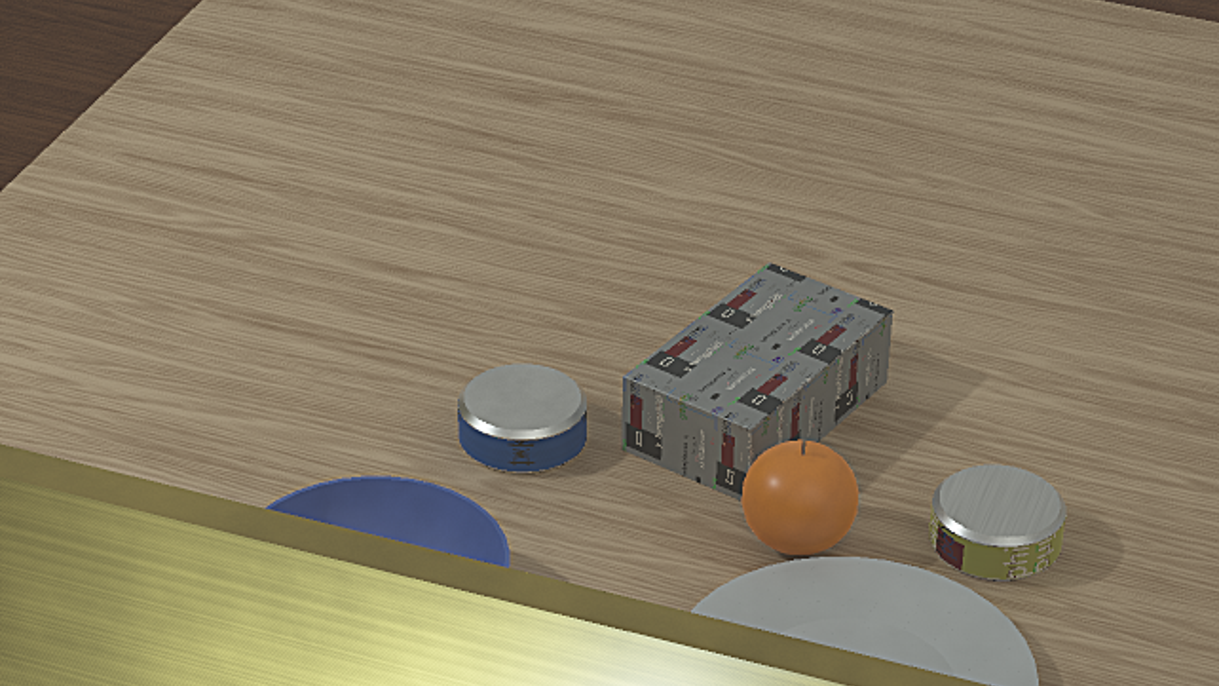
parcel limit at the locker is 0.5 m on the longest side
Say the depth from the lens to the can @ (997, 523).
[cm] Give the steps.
Actual size ≈ 8.3 cm
Edges: (930, 513), (1062, 532)
Apparent size = sqrt((1062 - 930)^2 + (532 - 513)^2) = 133 px
Focal length ≈ 2950 px
Depth = focal length * actual size / apparent size = 2950 * 8.3 / 133 = 184.1 cm
